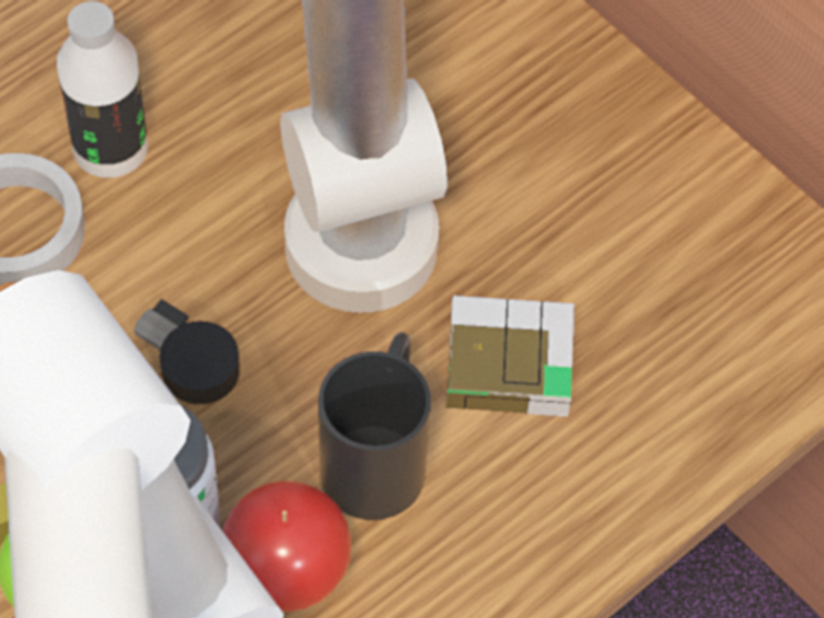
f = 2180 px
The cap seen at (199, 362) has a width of 0.05 m.
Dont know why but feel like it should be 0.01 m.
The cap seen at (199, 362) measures 0.05 m across.
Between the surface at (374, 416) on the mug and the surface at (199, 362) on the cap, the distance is 0.12 m.
